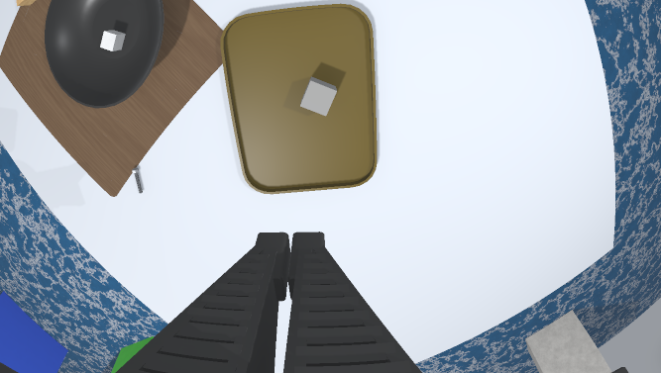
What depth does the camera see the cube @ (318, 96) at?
In camera coordinates, the cube @ (318, 96) has a depth of 33.2cm.
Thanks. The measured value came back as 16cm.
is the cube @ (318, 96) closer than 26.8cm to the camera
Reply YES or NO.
YES
